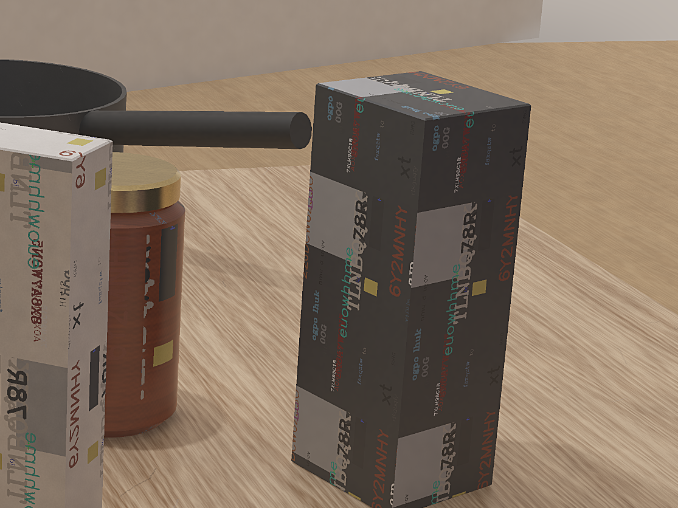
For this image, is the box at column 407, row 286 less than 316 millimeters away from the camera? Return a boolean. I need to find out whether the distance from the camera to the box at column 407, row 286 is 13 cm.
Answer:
False
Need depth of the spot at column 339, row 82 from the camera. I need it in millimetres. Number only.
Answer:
826
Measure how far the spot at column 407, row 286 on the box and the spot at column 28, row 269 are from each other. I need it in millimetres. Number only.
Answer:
168
